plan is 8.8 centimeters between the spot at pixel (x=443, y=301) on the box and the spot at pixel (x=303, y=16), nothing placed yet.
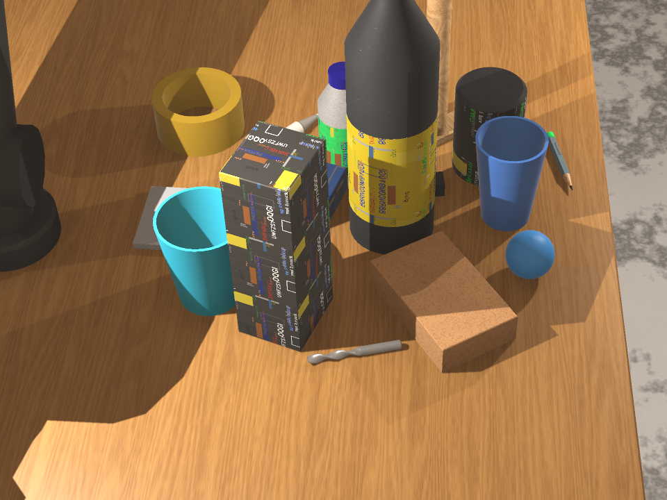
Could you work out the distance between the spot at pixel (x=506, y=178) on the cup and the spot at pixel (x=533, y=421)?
25.1 centimeters
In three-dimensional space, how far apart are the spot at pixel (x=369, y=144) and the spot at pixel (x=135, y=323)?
28.8 centimeters
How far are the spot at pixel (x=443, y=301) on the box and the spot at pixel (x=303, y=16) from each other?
53.7 centimeters
